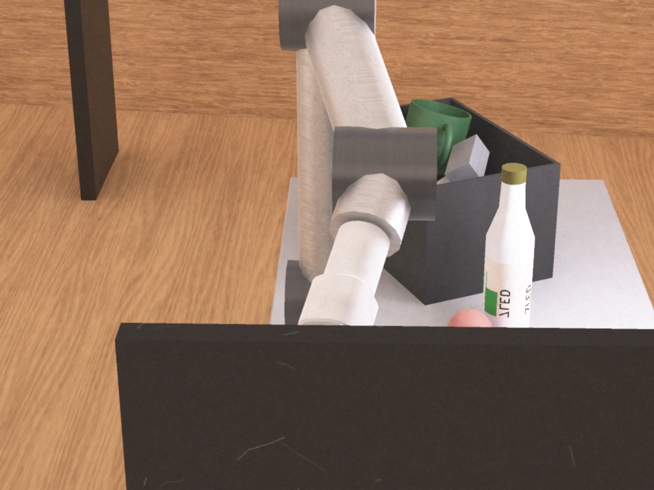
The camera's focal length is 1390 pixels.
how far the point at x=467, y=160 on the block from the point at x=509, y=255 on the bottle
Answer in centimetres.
22.4 cm
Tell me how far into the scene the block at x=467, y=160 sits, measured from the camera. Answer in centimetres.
188.3 cm
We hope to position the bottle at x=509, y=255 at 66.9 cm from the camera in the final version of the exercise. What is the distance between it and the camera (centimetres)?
170.2 cm
